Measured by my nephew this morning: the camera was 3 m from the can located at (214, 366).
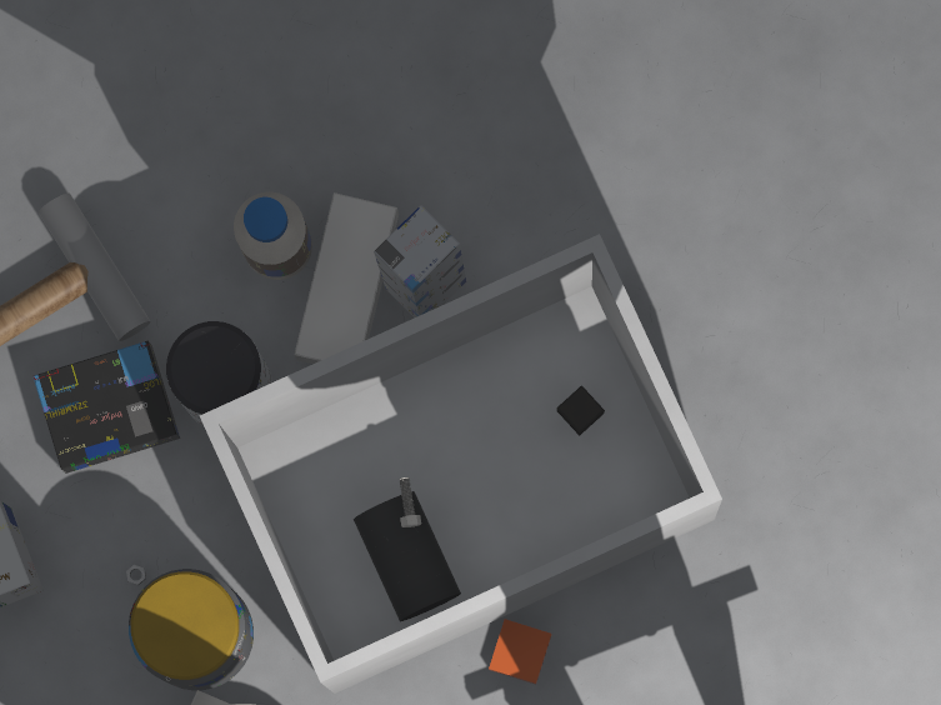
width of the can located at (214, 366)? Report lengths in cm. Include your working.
Distance ≈ 300.0 cm (your figure)
Opposite edges: (173, 393), (252, 340)
Apparent size = √((252 - 173)² + (393 - 340)²) = 95 px
Focal length ≈ 4270 px
Physical size = distance × apparent size / focal length = 300.0 × 95 / 4270 = 6.7 cm
